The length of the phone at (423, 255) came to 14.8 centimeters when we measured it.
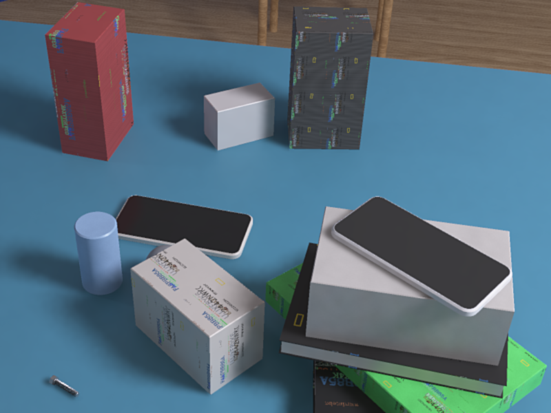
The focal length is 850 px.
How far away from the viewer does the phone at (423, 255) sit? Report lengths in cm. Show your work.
True size ~ 14.8 cm (from the question)
Endpoints: (352, 211), (493, 296)
Size in the image = sqrt((493 - 352)**2 + (296 - 211)**2) = 165 px
Distance = focal length * true size / size in the image = 850 * 14.8 / 165 = 76.2 cm
